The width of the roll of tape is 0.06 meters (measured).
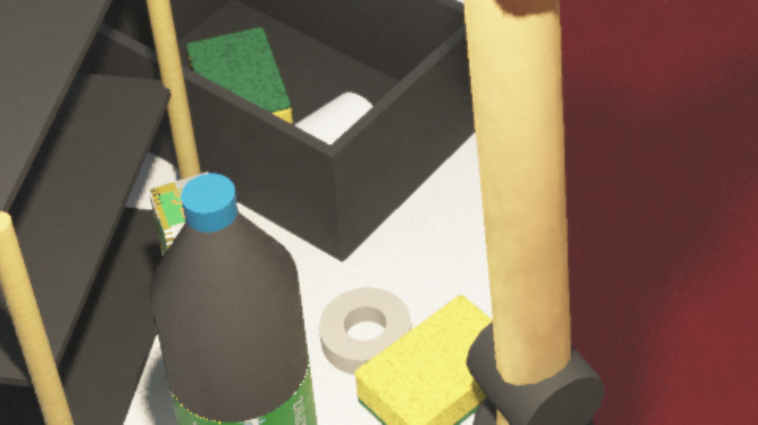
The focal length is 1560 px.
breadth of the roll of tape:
0.06 meters
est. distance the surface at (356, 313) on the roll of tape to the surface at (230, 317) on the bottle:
0.26 meters
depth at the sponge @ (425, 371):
0.95 meters
